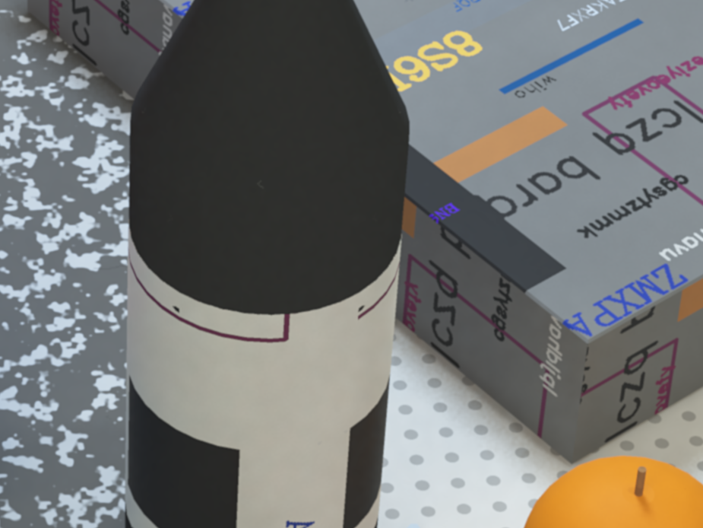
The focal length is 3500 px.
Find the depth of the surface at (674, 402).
44.9 in

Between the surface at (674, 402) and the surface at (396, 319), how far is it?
3.8 in

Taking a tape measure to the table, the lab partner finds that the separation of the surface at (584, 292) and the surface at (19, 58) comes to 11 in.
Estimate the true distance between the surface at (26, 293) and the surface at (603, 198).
8.2 in

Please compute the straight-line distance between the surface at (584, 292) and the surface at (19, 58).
11 in

